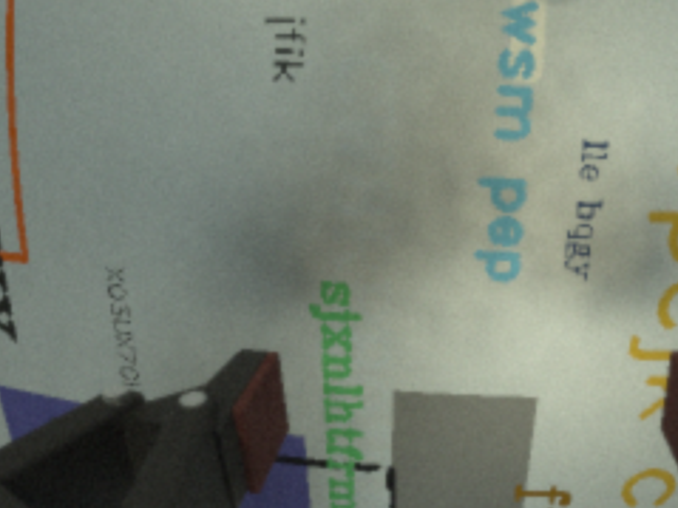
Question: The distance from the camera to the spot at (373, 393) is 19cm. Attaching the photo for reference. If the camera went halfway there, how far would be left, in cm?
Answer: 9.5 centimeters

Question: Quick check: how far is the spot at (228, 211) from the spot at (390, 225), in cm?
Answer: 4.6 centimeters

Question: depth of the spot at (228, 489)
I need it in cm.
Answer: 11.9 centimeters

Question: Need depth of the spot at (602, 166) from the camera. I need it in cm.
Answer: 15.7 centimeters

